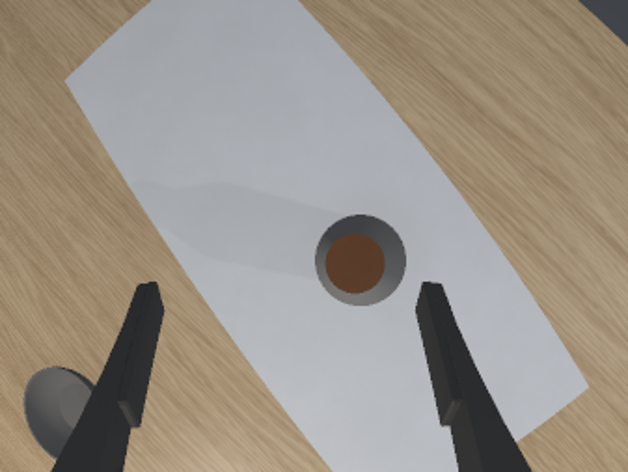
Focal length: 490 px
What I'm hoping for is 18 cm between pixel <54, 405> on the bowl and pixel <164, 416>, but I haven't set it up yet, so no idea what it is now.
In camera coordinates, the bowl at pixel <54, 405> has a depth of 45.4 cm.
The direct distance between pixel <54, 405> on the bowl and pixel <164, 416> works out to 13.3 cm.
